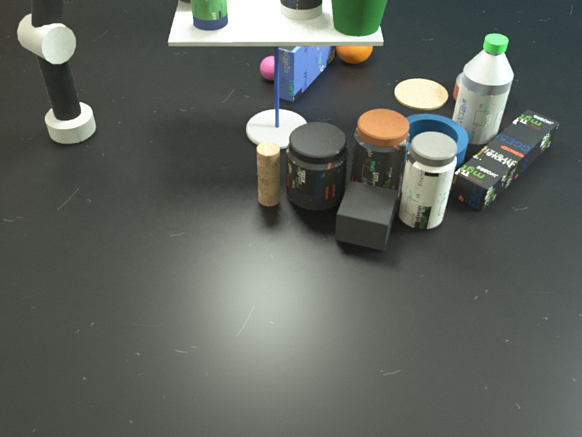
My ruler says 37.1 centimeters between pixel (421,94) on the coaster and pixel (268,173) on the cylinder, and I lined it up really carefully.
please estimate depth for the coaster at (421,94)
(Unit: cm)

106.6 centimeters.

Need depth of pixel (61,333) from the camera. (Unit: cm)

72 centimeters.

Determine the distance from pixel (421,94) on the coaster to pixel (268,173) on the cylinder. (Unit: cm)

37.1 centimeters.

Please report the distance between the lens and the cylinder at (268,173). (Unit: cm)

83.2 centimeters.

